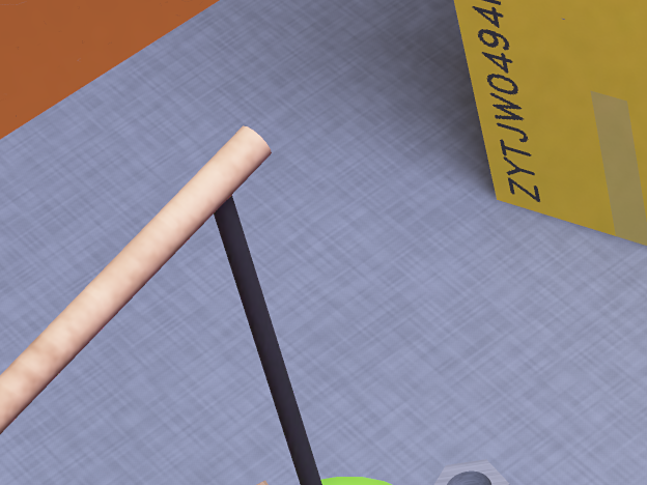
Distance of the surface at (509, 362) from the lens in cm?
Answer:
79.1 cm
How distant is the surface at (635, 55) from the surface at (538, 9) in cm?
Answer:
3 cm
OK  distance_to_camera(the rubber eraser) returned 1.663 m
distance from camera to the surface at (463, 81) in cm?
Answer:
87.6 cm
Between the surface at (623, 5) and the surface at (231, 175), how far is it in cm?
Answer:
38.4 cm
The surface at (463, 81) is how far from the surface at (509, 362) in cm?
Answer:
11.9 cm
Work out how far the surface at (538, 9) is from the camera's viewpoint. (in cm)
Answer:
76.3 cm
